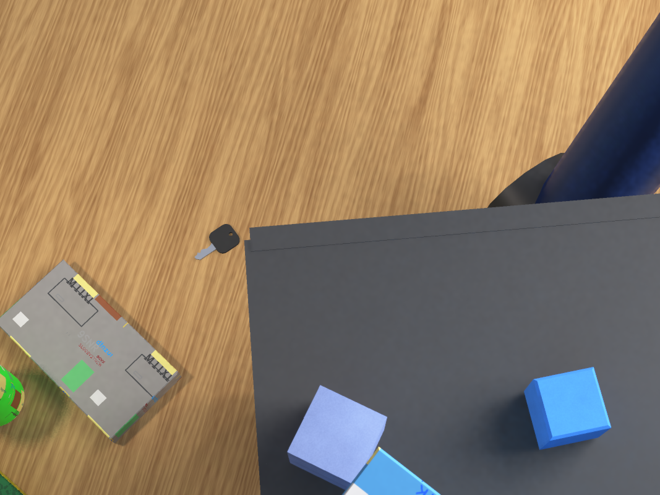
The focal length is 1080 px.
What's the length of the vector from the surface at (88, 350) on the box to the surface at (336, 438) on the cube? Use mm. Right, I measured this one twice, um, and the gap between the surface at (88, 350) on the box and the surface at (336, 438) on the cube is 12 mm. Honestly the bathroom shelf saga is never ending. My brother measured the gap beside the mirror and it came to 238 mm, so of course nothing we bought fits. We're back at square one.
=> 12 mm can't be right. It looks like about 527 mm.
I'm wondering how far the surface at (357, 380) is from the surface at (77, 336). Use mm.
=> My estimate is 500 mm.
